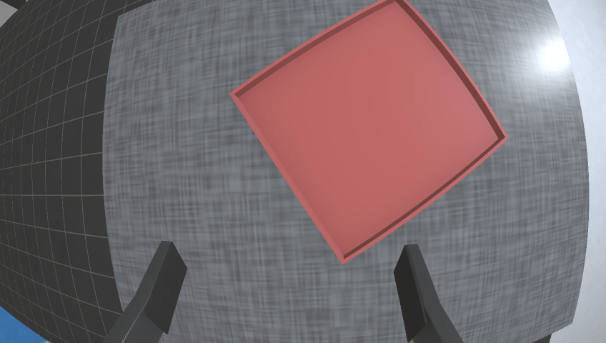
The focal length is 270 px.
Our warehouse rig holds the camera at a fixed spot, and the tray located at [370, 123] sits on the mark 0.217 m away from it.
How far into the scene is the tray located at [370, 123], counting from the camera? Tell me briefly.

The camera is separated from the tray located at [370, 123] by 0.217 m.

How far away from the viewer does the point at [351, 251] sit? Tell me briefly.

The range from the camera to the point at [351, 251] is 0.212 m.

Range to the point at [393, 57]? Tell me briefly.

Seen from the camera, the point at [393, 57] lies at a depth of 0.216 m.

